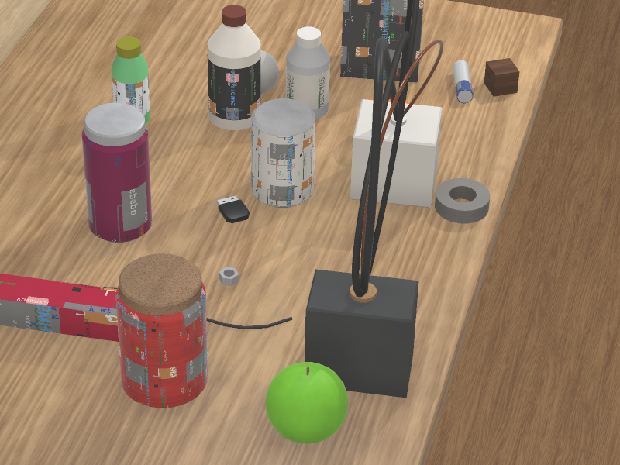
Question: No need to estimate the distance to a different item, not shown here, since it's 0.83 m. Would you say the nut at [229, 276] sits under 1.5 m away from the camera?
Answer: No

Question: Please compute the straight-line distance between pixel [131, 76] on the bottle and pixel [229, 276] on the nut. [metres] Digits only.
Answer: 0.32

